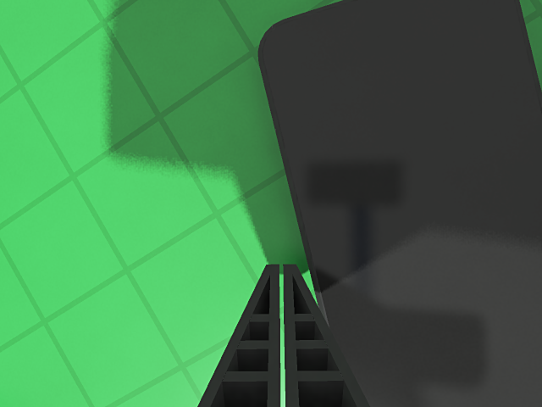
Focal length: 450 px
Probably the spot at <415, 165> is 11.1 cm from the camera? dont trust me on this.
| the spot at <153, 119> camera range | 14.5 cm |
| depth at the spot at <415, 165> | 12.3 cm |
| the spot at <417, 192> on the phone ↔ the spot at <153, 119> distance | 8.5 cm |
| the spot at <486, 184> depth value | 12 cm |
